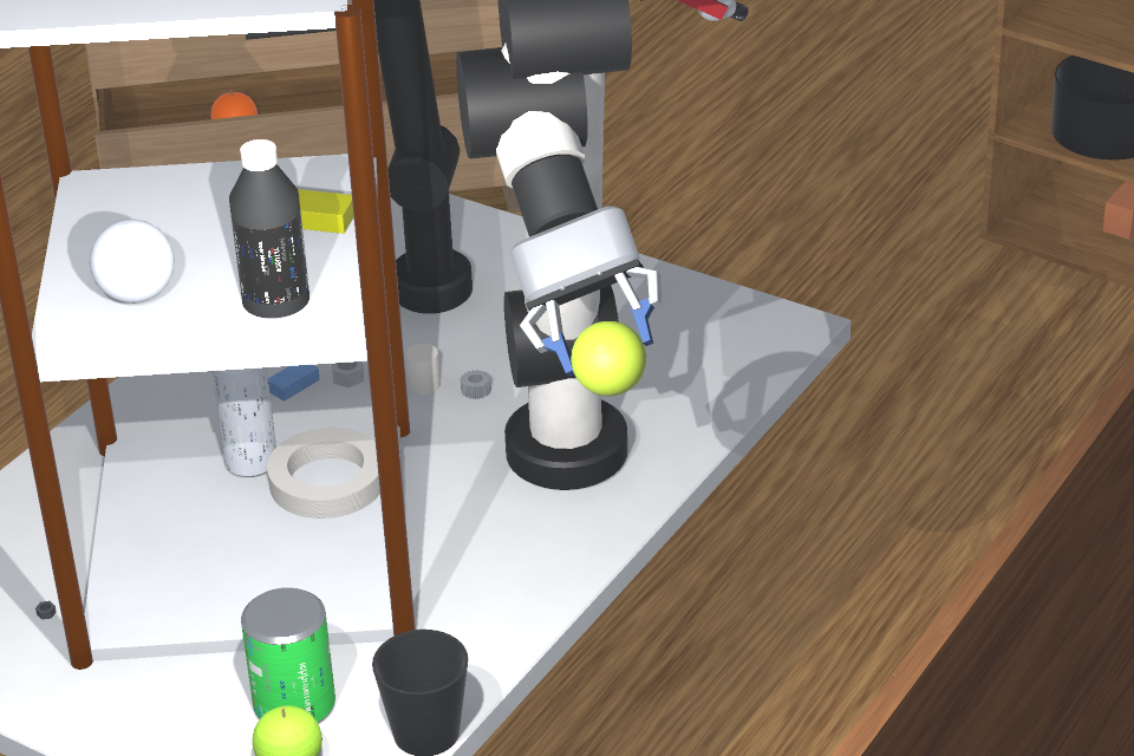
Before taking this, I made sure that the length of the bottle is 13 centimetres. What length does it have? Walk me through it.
True span = 13.0 cm (from the question)
So the length is 13.0 cm.
